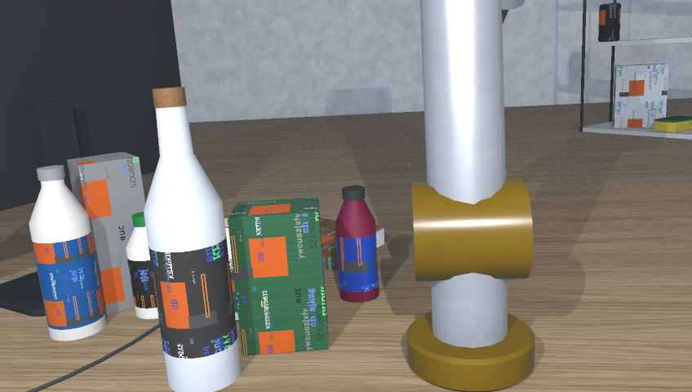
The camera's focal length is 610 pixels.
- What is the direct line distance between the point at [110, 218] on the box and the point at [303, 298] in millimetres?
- 306mm
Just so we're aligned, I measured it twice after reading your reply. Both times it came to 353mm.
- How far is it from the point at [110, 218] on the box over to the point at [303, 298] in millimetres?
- 353mm
